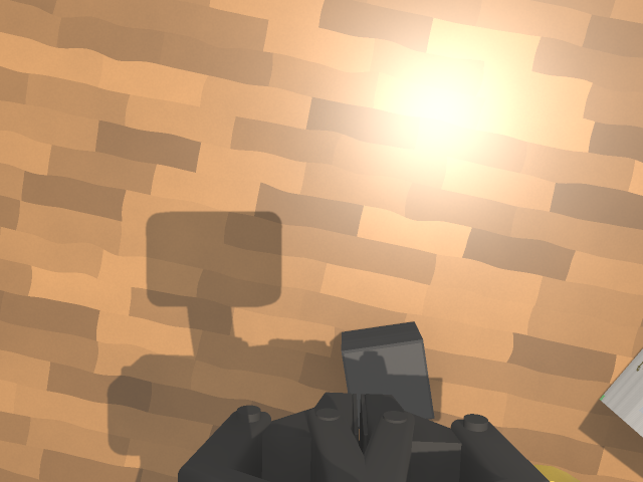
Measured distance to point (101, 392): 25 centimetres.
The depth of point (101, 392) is 25 centimetres.
